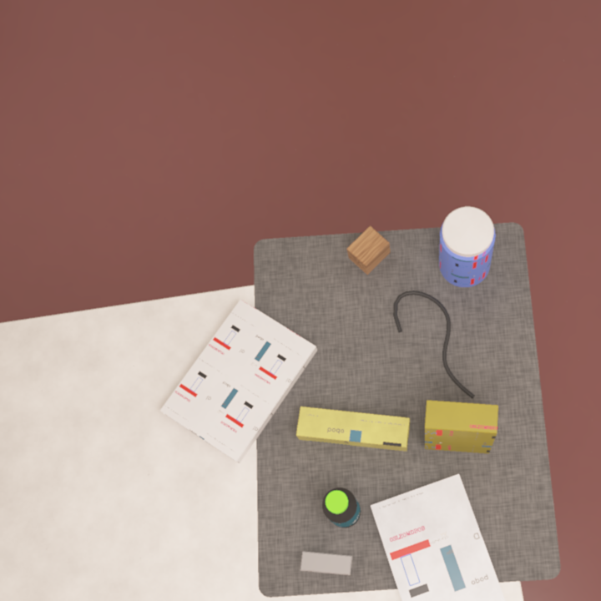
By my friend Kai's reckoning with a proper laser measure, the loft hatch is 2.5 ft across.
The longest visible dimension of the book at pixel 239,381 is 0.7 ft.
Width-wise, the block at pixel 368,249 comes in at 0.2 ft.
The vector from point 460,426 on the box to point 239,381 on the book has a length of 1.3 ft.
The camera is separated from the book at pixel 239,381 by 4.8 ft.
